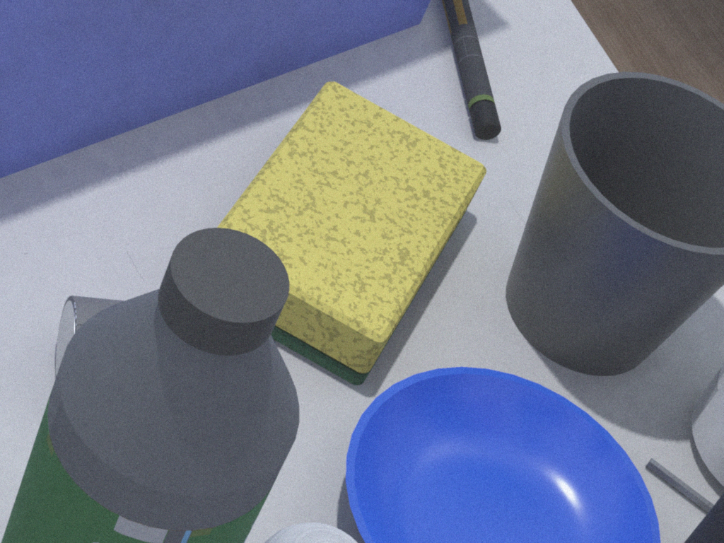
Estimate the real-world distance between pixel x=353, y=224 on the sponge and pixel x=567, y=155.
about 8.2 centimetres
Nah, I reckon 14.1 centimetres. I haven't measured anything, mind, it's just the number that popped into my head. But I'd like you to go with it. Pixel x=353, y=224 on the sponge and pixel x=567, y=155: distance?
about 8.2 centimetres
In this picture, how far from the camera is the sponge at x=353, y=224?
about 67.7 centimetres
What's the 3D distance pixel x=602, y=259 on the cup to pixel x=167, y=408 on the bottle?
about 23 centimetres
